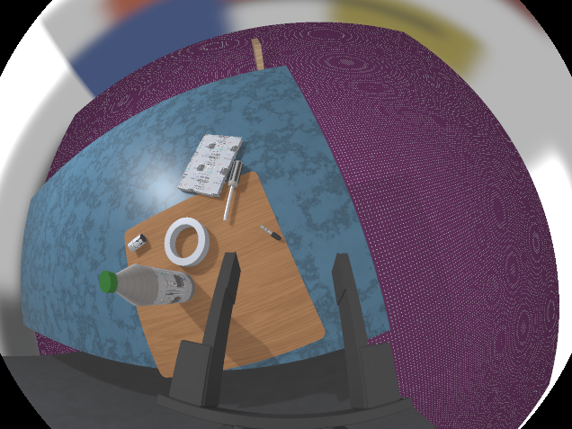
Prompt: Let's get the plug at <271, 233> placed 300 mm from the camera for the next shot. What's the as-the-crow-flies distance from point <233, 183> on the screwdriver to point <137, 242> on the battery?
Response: As the crow flies, point <233, 183> on the screwdriver to point <137, 242> on the battery is 288 mm.

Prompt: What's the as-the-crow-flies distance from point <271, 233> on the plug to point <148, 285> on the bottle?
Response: The vector from point <271, 233> on the plug to point <148, 285> on the bottle has a length of 251 mm.

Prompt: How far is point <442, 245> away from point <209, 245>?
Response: From point <442, 245> to point <209, 245> it is 1641 mm.

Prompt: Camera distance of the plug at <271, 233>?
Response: The distance from the camera to the plug at <271, 233> is 400 mm.

